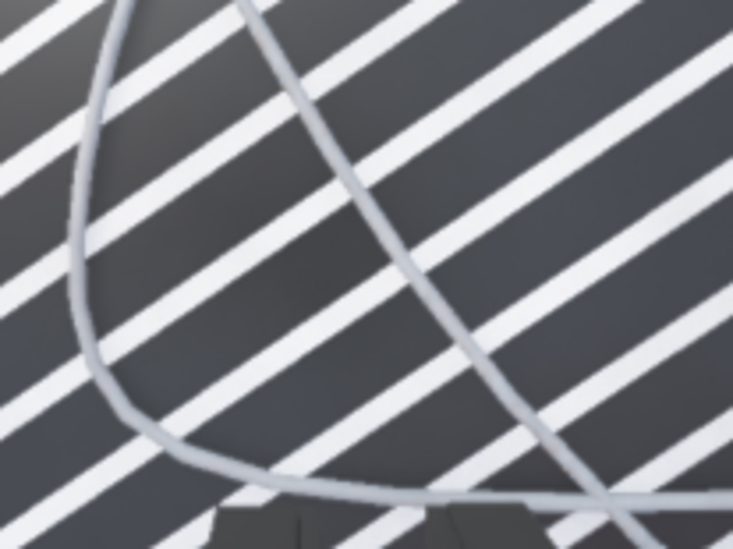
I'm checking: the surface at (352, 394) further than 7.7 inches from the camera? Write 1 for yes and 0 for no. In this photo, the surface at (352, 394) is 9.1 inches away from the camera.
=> 1
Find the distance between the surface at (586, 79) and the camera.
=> The depth is 8.8 inches.
